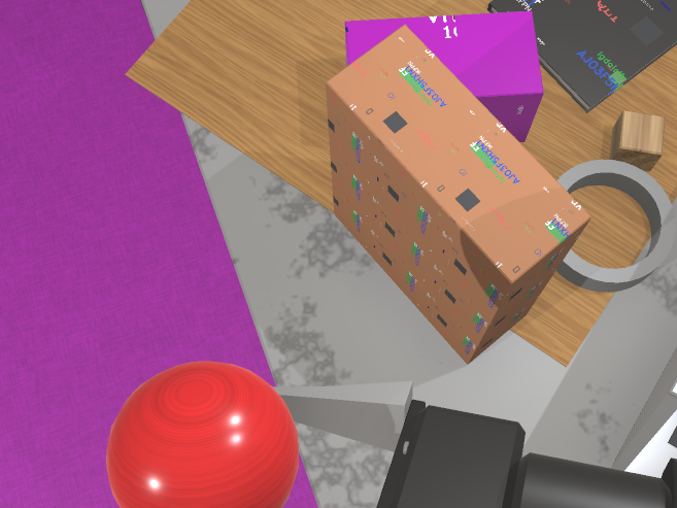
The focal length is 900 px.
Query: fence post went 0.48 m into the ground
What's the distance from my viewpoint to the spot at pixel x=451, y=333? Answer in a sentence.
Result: The distance from the camera to the spot at pixel x=451, y=333 is 0.629 m.
